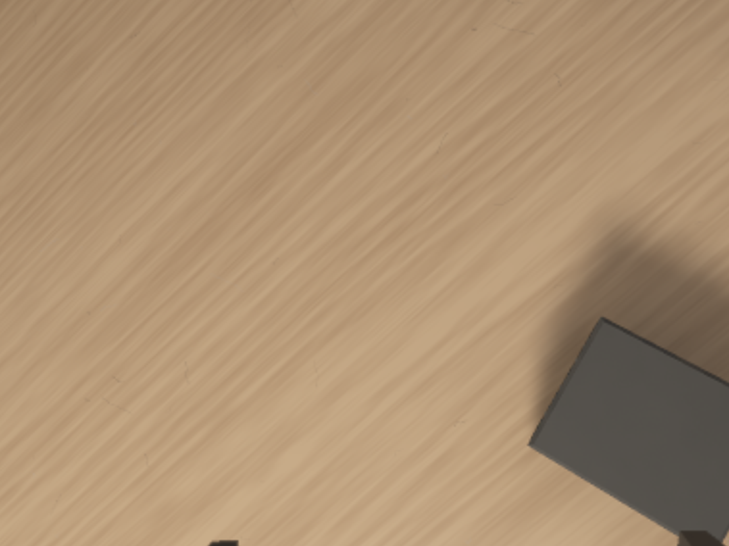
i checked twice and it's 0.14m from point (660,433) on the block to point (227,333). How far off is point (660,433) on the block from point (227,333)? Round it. 0.14m
